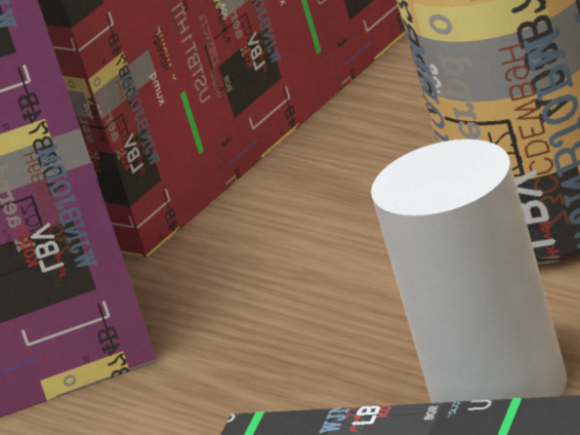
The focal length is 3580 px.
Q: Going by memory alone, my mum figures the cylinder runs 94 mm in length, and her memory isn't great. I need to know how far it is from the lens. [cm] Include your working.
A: Physical size ≈ 8.1 cm
Endpoints: (431, 144), (499, 398)
Size in pixels = √((499 − 431)² + (398 − 144)²) = 263 px
Distance from the camera = focal length × physical size / size in pixels = 3580 × 8.1 / 263 = 110.3 cm
